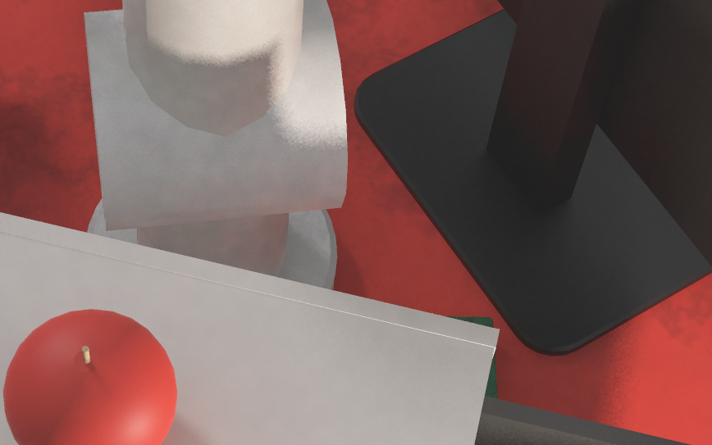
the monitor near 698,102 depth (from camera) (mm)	956
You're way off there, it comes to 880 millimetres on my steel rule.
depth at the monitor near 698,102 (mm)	880
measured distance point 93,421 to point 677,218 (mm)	409
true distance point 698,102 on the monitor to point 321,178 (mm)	184
